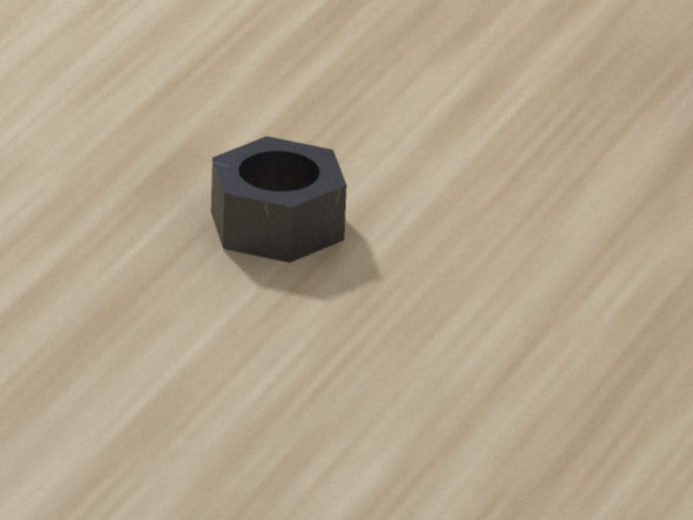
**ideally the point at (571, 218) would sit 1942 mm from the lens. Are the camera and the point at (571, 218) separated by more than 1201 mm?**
No.

